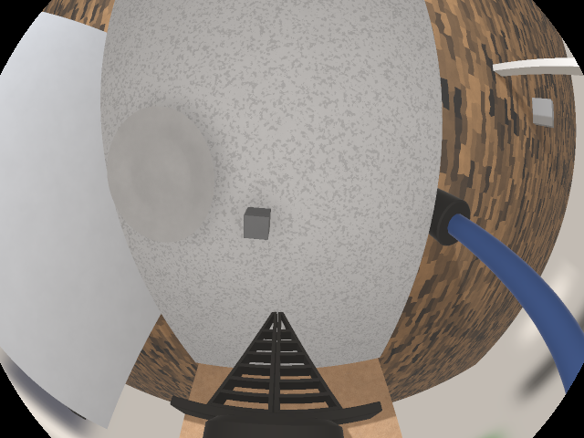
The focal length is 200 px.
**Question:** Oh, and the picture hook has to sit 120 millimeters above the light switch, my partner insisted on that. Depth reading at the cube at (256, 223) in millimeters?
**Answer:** 251 millimeters.

